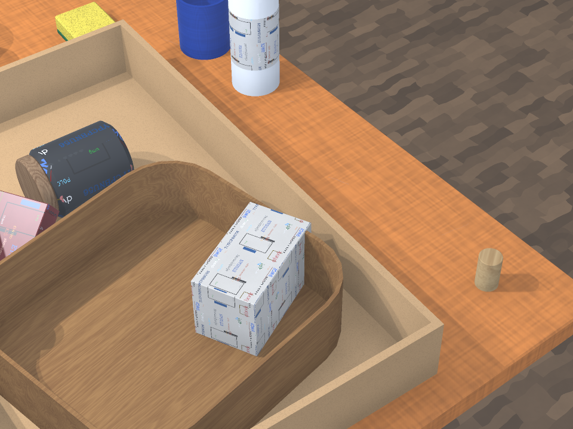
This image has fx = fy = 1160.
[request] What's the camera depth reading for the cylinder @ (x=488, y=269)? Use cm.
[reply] About 118.3 centimetres from the camera.
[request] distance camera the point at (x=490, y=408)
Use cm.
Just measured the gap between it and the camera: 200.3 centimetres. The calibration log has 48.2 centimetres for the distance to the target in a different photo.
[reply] The camera is 200.3 centimetres from the point at (x=490, y=408).
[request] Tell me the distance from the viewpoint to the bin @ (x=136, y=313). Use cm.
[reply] 120.2 centimetres from the camera.
